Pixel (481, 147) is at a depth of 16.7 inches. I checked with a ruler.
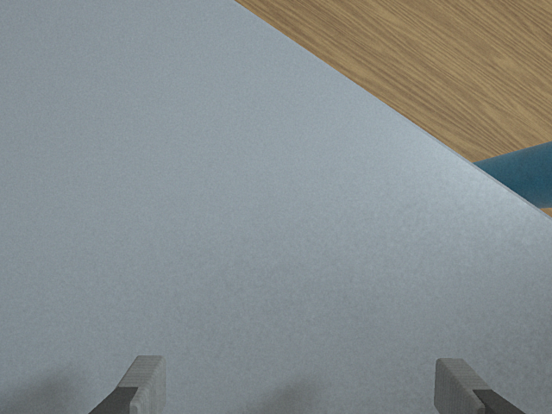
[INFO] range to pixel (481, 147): 16.7 inches
